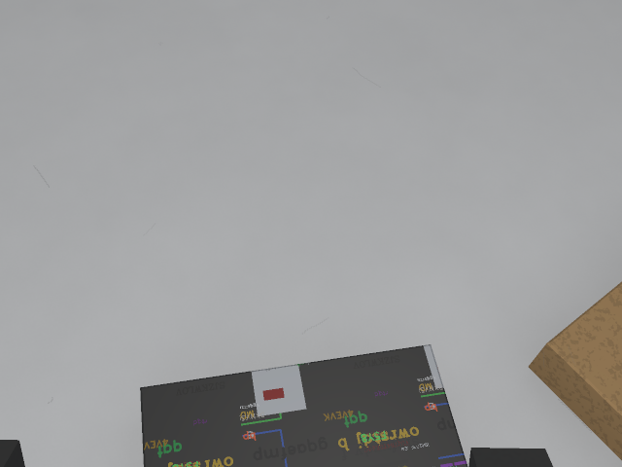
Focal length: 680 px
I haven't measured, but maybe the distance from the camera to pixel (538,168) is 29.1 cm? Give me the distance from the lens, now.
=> 36.1 cm
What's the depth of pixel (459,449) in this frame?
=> 24.7 cm
